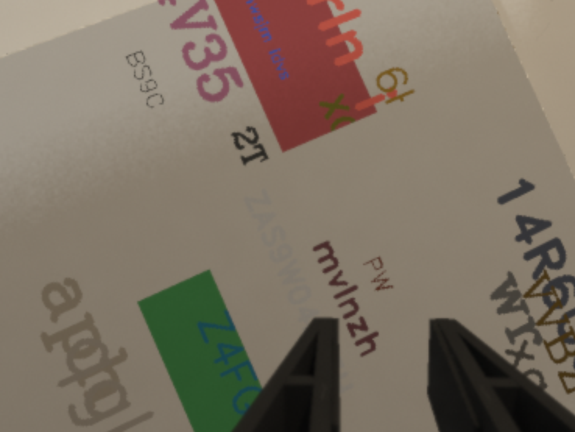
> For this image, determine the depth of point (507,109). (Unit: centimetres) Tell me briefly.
The scene depth at point (507,109) is 16.8 centimetres.
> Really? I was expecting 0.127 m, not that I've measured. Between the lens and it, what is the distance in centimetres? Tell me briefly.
The depth of point (507,109) is 16.8 centimetres.
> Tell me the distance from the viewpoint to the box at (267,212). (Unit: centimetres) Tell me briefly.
The box at (267,212) sits 16.2 centimetres from the camera.
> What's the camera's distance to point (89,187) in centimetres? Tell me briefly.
Measured from the camera, point (89,187) is 15.9 centimetres away.
